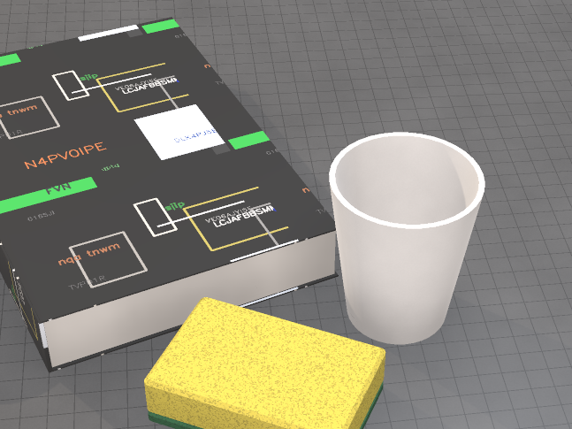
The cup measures 68 millimetres across.
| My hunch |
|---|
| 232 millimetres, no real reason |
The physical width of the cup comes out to 68 millimetres.
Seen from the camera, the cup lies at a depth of 587 millimetres.
